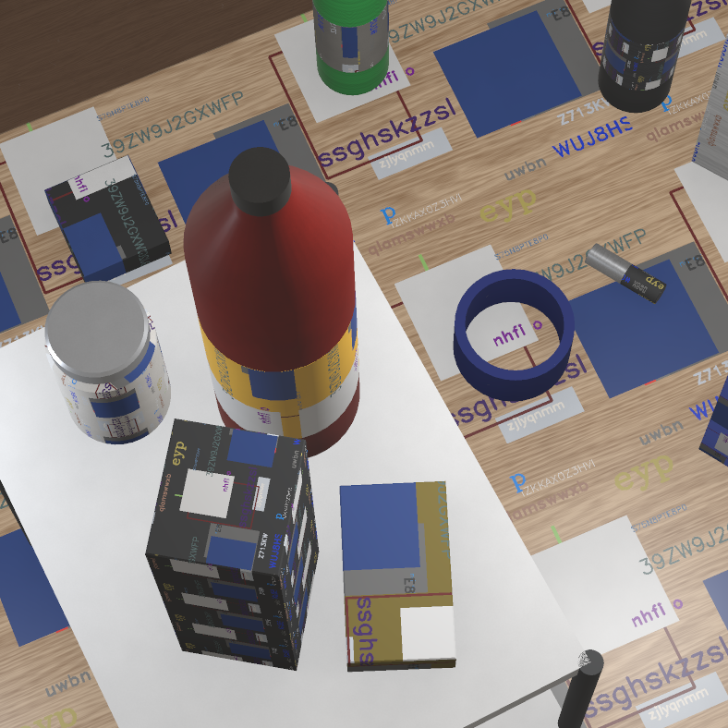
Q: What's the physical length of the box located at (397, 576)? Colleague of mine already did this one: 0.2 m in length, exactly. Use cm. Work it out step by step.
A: True span: about 20.0 cm (your figure)
So the length is 20.0 cm.
